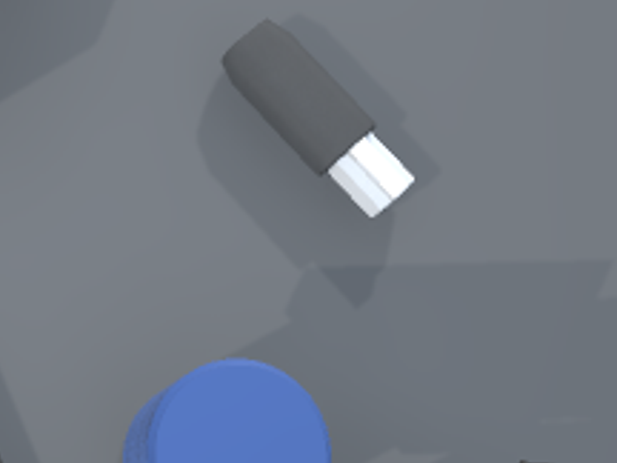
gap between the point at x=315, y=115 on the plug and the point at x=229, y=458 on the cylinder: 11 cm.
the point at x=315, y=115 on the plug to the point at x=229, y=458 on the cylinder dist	11 cm
